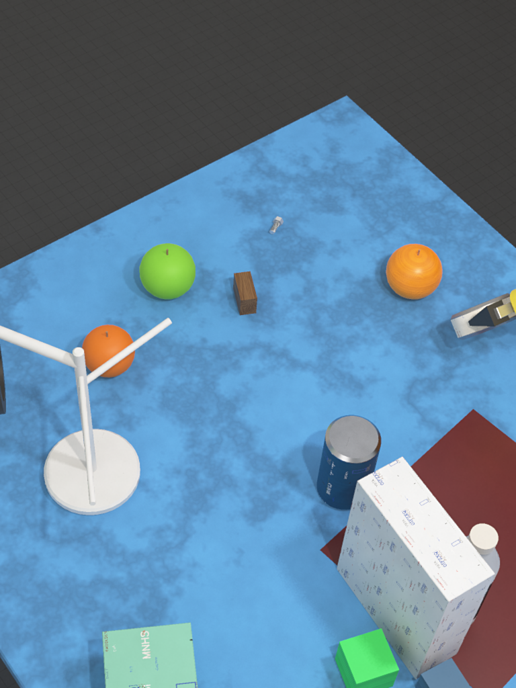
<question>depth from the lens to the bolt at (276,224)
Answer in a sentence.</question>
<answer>It's roughly 1.76 m from the lens.</answer>
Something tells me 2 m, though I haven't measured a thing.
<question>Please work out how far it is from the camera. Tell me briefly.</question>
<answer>Somewhere near 1.76 m.</answer>
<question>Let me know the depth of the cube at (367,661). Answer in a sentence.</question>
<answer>It's roughly 1.34 m from the lens.</answer>
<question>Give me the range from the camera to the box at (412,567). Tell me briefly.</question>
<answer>Roughly 1.25 m from the viewpoint.</answer>
